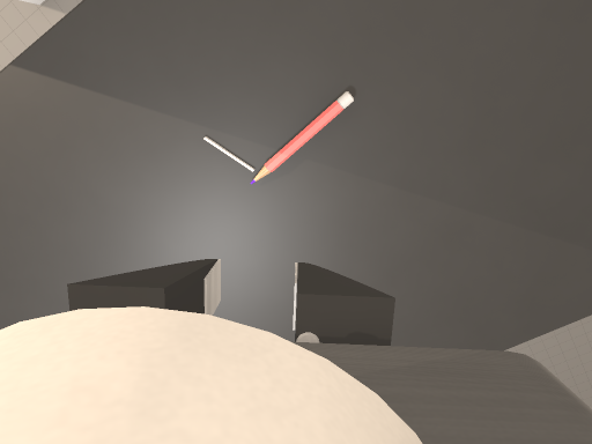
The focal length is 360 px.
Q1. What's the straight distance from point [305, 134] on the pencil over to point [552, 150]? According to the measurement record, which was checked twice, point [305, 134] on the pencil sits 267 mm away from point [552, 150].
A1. 267 mm

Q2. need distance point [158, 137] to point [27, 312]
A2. approx. 319 mm

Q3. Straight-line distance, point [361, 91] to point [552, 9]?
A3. approx. 187 mm

